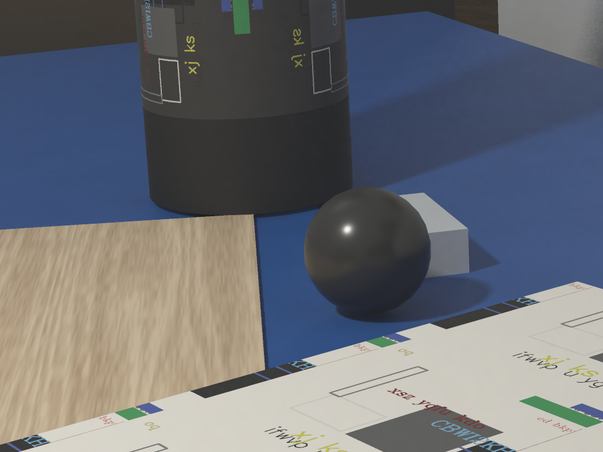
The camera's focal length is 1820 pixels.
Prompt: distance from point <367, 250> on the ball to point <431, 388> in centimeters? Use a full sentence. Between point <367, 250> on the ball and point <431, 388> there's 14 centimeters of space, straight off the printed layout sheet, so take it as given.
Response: Measured point to point, point <367, 250> on the ball and point <431, 388> are 14 centimeters apart.

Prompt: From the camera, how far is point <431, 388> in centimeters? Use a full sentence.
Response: Point <431, 388> is at a depth of 45 centimeters.

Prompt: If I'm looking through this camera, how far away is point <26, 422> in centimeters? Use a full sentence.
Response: The camera sees point <26, 422> at a depth of 53 centimeters.

